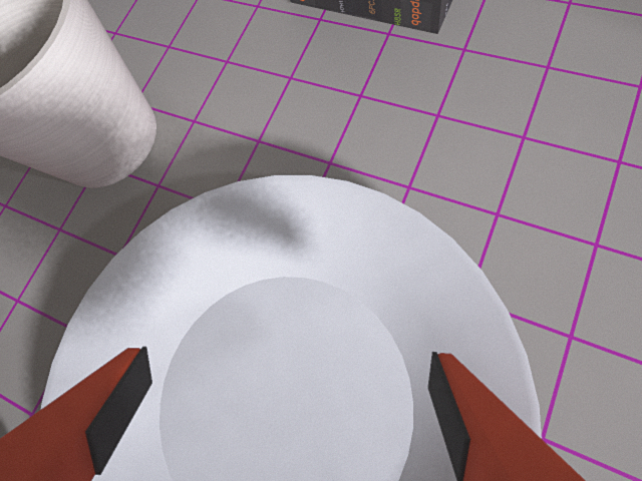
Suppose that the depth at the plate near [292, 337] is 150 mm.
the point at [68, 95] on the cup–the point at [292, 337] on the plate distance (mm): 106
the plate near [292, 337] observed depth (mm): 150
